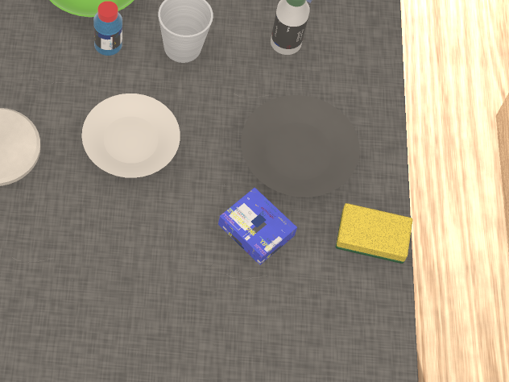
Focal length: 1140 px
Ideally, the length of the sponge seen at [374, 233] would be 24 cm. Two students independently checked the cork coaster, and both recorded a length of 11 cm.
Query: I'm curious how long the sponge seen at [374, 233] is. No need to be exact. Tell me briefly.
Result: Roughly 10 cm at its longest.
